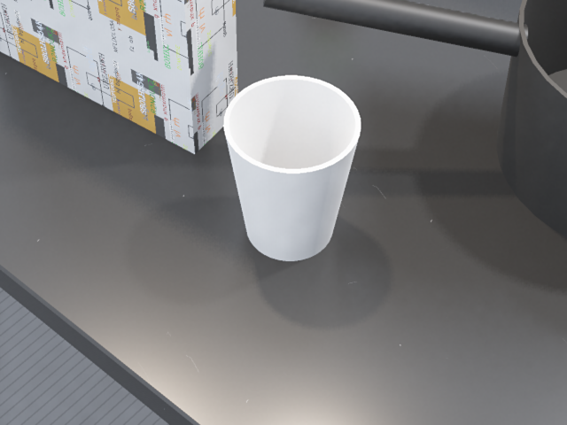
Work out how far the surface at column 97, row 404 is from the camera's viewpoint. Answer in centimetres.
153.5 cm
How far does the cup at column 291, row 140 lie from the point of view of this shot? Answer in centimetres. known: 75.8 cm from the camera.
75.8 cm
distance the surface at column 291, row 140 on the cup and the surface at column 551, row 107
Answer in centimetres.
17 cm
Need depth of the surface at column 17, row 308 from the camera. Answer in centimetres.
163.5 cm
